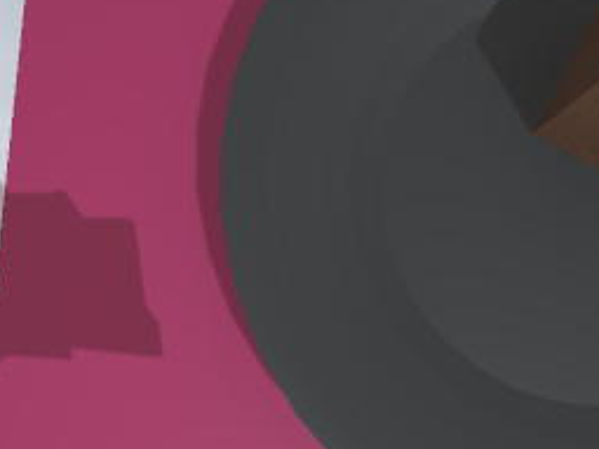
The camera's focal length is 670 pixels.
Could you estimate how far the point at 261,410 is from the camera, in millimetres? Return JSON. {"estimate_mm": 181}
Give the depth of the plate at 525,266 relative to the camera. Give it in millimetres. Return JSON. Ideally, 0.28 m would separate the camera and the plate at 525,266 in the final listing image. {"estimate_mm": 192}
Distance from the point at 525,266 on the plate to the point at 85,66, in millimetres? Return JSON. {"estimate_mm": 137}
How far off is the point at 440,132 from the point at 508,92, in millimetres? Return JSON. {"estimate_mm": 23}
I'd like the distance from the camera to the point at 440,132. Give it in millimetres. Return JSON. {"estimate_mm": 198}
